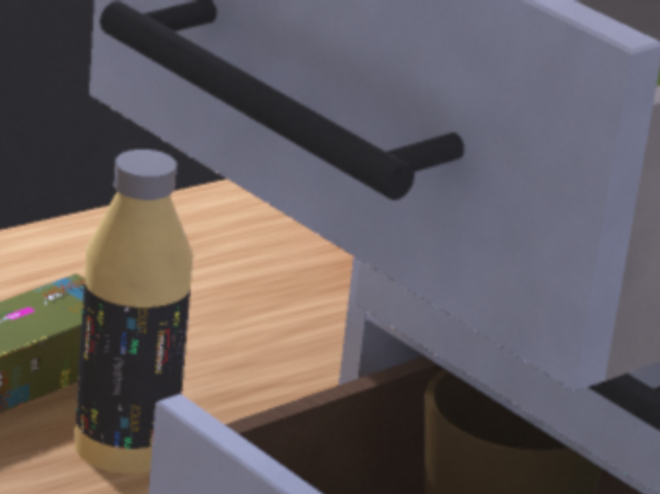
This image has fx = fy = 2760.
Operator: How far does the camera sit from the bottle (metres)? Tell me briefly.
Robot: Close to 1.37 m.
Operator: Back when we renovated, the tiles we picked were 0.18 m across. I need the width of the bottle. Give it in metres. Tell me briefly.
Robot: Something like 0.05 m.
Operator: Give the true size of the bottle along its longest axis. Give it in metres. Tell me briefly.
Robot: About 0.17 m, I think.
